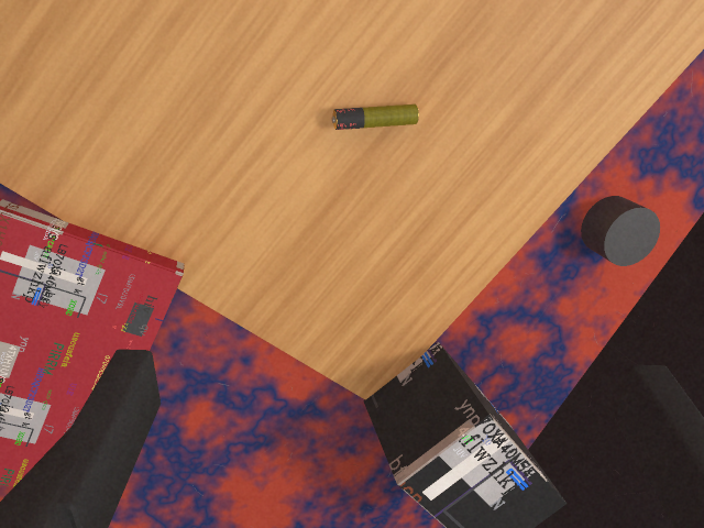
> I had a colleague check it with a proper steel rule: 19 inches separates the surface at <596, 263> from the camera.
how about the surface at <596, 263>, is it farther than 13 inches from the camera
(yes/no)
Yes.
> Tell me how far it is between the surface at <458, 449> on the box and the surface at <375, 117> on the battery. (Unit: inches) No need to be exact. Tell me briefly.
Straight line: 9 inches.
